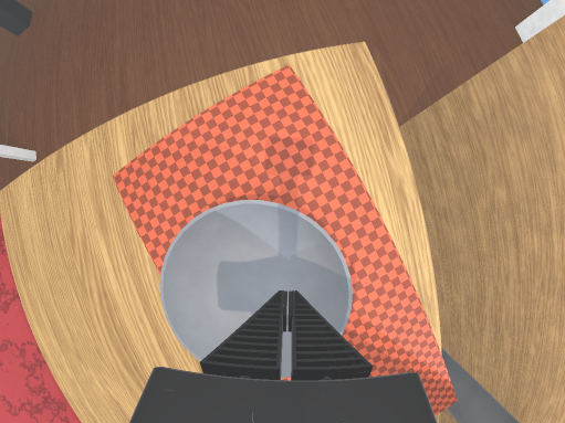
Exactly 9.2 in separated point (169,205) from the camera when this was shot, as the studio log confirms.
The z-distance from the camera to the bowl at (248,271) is 9.1 in.
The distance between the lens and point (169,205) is 9.2 in.
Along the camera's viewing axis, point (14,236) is 9.5 in out.
